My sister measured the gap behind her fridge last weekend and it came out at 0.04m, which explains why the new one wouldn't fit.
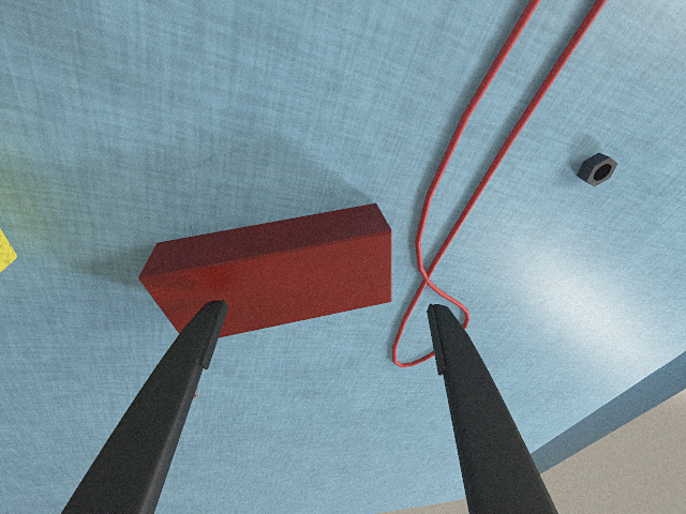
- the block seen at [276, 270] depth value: 0.12m
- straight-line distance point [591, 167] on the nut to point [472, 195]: 0.06m
